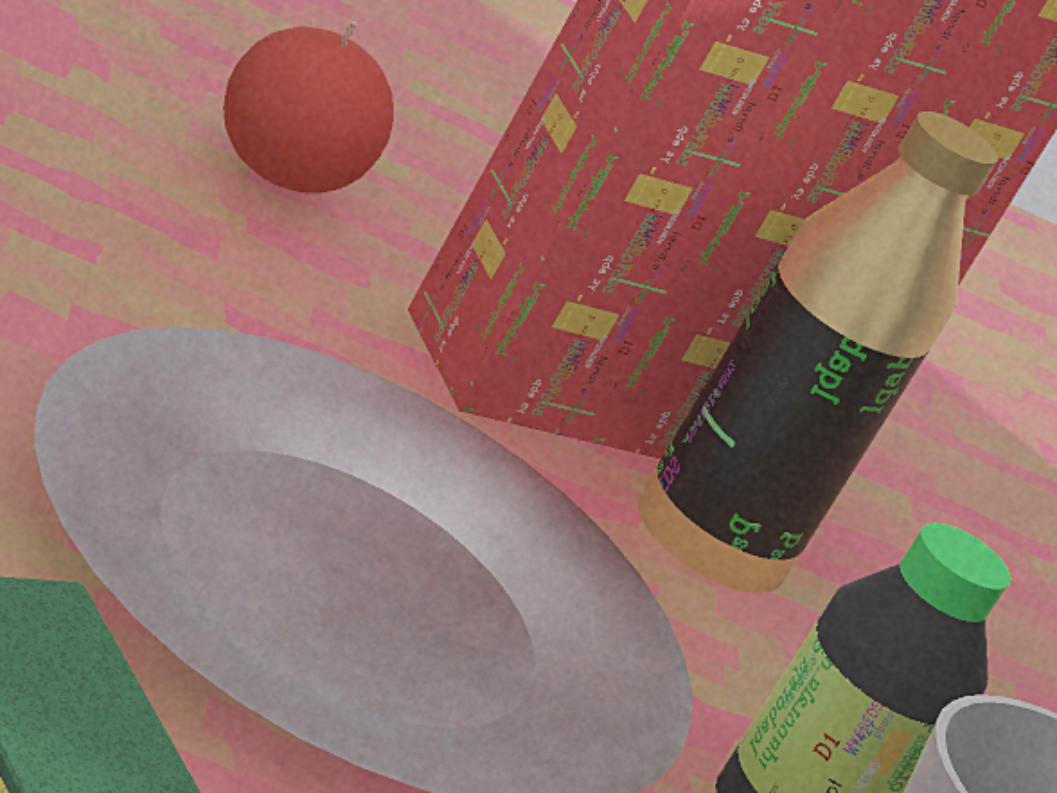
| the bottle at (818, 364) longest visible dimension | 180 mm |
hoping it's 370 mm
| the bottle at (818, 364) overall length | 180 mm |
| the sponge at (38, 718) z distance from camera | 919 mm |
